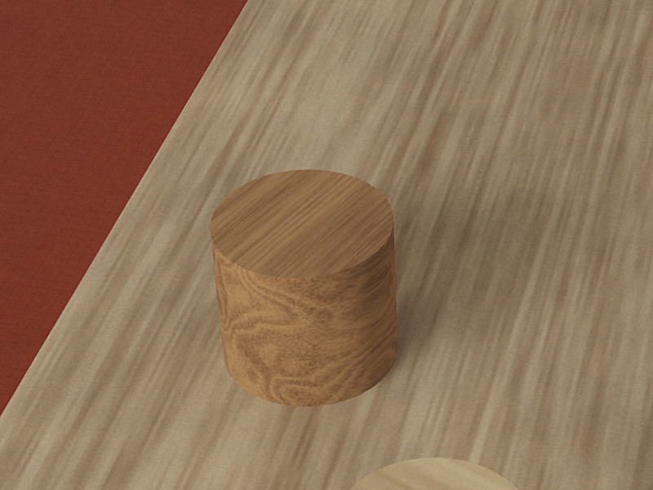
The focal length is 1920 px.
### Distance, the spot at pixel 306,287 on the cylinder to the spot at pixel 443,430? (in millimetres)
approx 56 mm

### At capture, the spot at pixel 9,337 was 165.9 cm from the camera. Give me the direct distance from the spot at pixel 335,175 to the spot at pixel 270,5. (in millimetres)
I get 178 mm.

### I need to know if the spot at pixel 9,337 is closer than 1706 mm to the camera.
Yes

